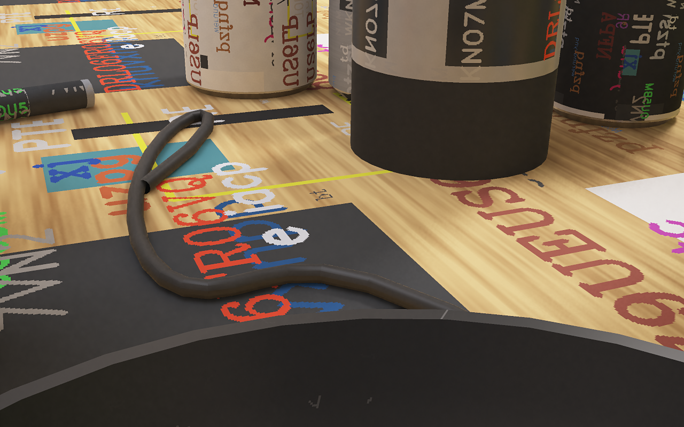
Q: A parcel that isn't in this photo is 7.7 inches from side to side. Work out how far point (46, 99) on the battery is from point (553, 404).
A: roughly 13.1 inches
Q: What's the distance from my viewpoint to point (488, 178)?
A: It's 12.6 inches away.
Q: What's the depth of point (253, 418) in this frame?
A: Close to 4.7 inches.
